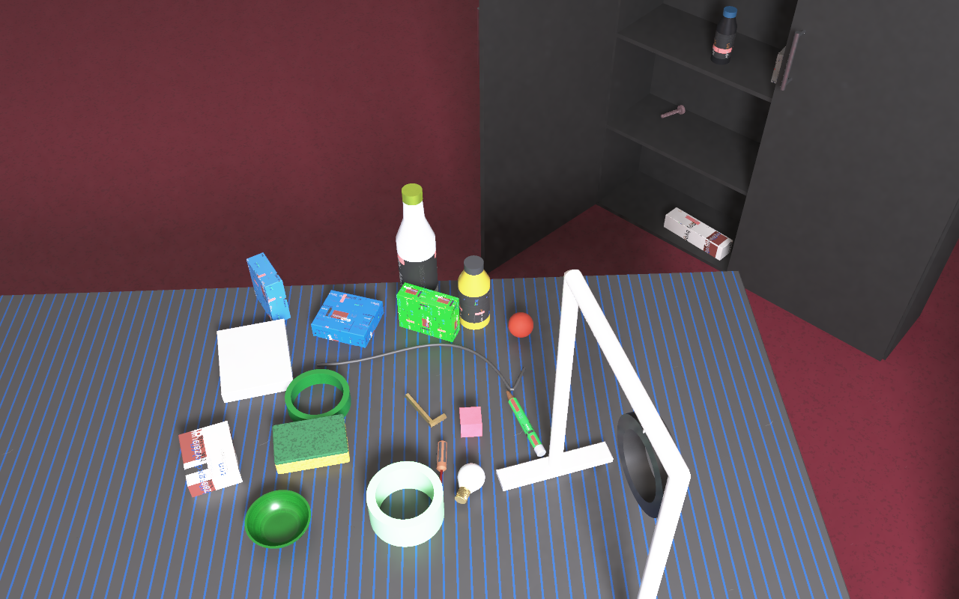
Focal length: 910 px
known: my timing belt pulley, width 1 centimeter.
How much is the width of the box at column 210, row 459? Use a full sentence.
Width-wise, the box at column 210, row 459 comes in at 7 centimeters.
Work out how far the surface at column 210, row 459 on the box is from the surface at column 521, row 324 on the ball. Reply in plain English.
Straight-line distance, the surface at column 210, row 459 on the box to the surface at column 521, row 324 on the ball: 49 centimeters.
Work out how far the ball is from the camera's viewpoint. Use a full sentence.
Along the camera's viewing axis, the ball is 140 centimeters out.
